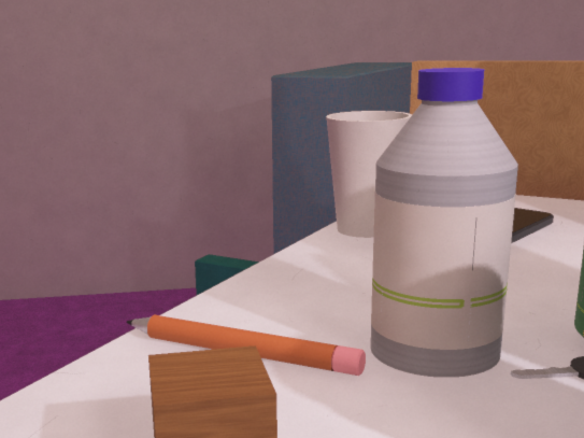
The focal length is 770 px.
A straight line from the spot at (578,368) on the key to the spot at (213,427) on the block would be 0.206 meters long.
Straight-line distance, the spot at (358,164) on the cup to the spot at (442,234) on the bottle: 0.253 meters.
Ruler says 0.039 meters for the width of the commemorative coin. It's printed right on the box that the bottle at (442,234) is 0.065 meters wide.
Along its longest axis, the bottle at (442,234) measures 0.147 meters.
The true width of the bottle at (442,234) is 0.065 meters.
